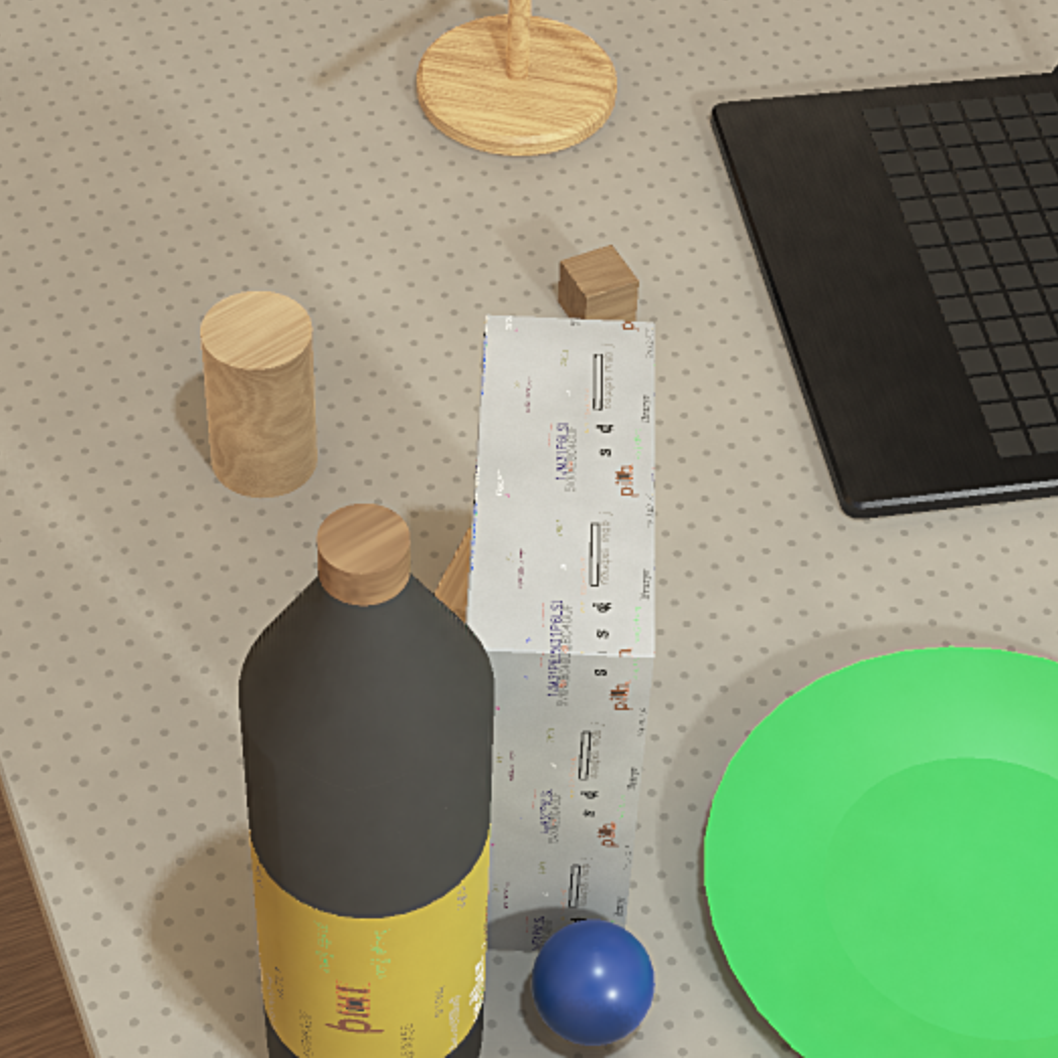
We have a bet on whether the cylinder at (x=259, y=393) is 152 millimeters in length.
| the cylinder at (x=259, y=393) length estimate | 101 millimeters |
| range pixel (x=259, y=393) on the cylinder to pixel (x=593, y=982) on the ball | 330 millimeters |
